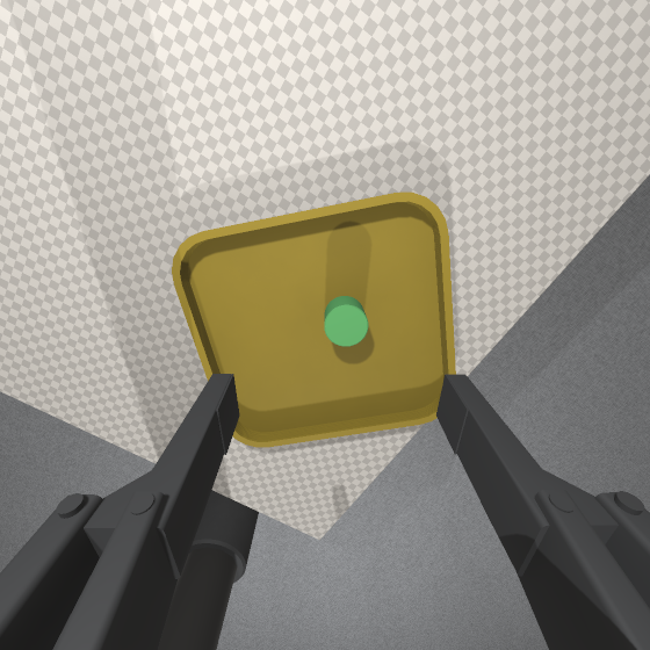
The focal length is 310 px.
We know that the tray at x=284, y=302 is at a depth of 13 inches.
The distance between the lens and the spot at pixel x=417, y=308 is 13 inches.
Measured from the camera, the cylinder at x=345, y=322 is 11.7 inches away.
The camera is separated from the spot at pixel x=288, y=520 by 17.3 inches.
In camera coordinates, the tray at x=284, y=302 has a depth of 13 inches.
